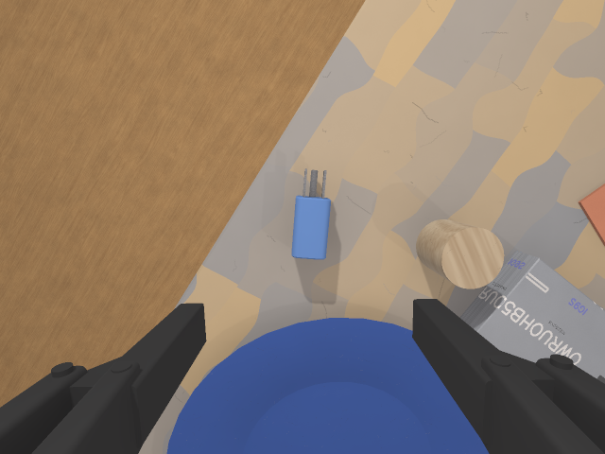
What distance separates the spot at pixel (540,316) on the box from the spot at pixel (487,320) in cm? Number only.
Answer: 3.7
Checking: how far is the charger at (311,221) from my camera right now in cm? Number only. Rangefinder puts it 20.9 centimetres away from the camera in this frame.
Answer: 20.9
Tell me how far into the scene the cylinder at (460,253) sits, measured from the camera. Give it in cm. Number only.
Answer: 19.8
